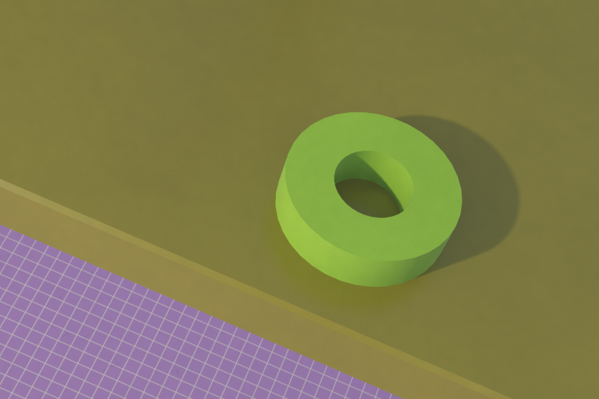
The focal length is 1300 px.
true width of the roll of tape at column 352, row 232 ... 7 centimetres
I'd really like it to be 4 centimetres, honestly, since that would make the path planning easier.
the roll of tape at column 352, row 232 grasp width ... 7 centimetres
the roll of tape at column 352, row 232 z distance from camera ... 49 centimetres
